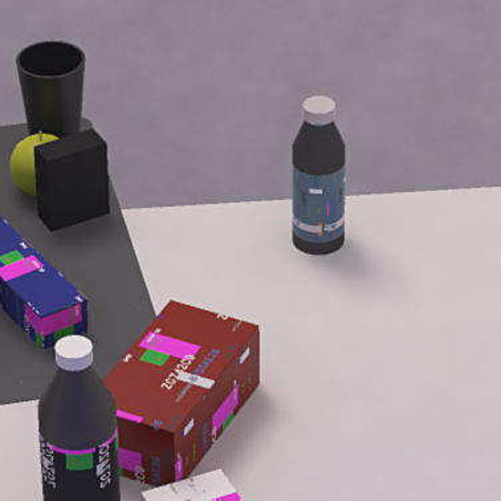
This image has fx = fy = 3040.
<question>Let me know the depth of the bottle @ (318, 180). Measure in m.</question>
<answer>~2.86 meters</answer>
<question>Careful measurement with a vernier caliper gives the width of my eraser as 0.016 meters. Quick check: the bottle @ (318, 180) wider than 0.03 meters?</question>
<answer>Yes</answer>
